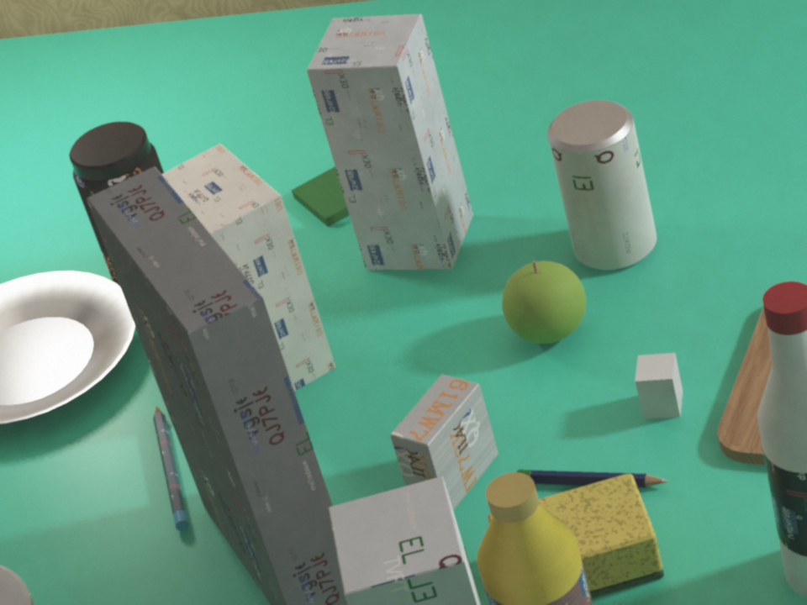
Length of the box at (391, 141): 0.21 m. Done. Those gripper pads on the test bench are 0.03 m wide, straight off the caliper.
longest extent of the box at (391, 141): 0.21 m
